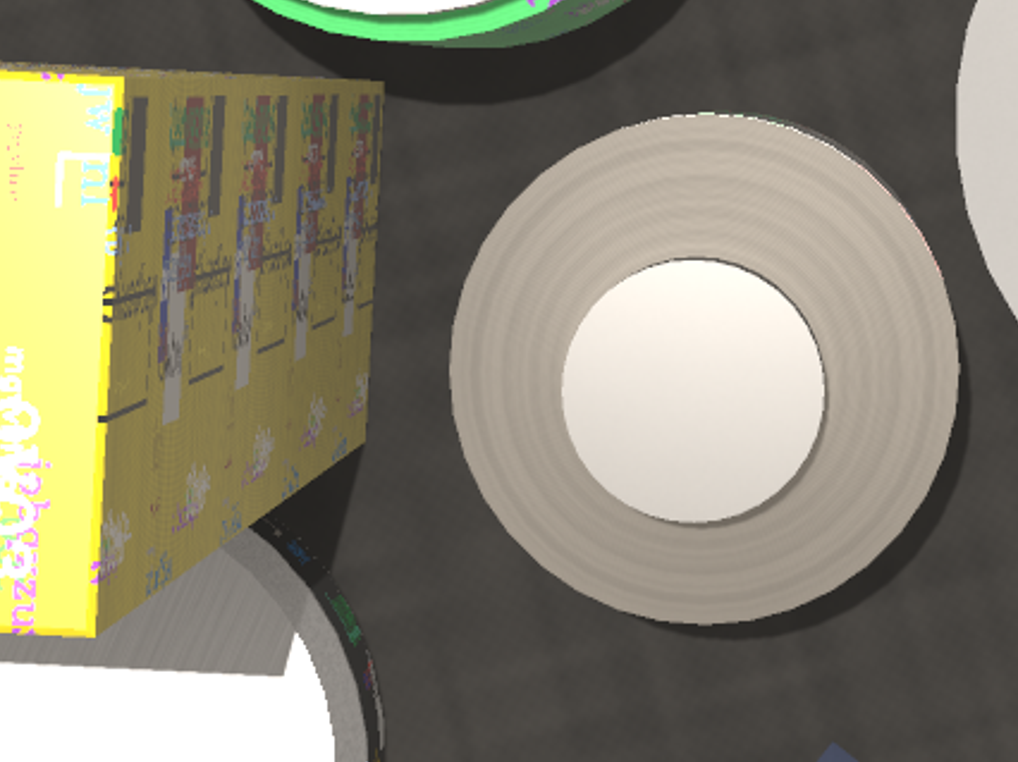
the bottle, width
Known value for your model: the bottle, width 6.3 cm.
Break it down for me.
Real size ≈ 6.3 cm (given)
Answer: 6.3 cm
